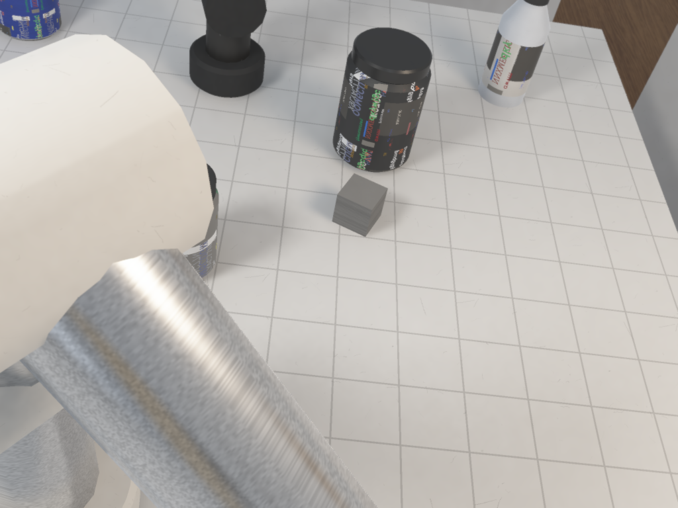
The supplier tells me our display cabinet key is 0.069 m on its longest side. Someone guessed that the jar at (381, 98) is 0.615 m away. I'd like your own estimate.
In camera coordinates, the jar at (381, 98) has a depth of 0.701 m.
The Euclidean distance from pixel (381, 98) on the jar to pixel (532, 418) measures 0.307 m.
